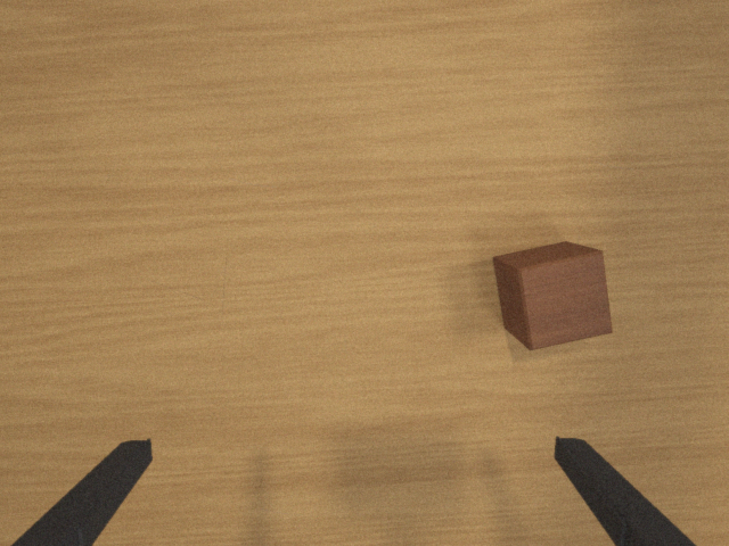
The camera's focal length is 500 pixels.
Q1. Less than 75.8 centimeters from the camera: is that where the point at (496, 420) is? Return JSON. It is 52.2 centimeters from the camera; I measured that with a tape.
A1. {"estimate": true}

